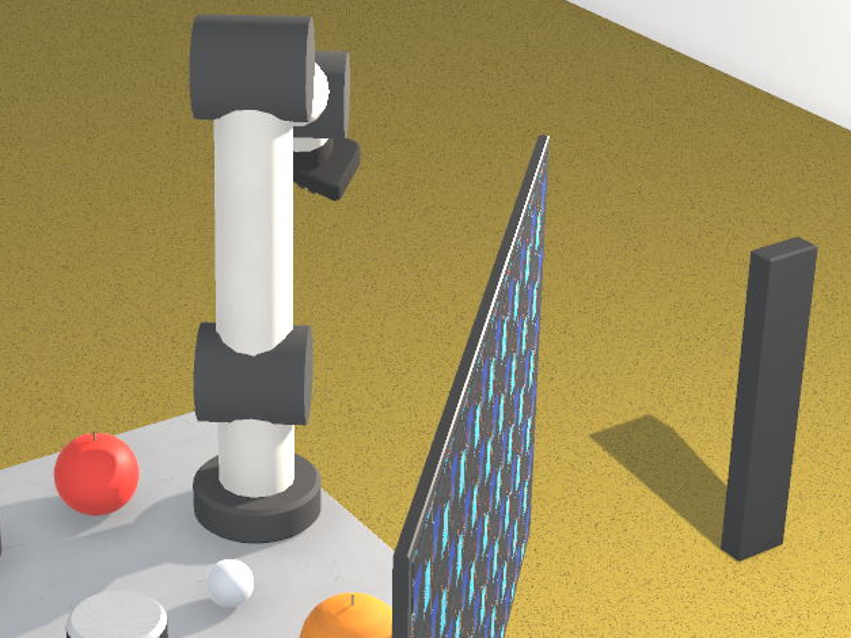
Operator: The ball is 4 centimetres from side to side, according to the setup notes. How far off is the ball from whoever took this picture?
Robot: 174 centimetres
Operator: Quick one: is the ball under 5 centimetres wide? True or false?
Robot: true
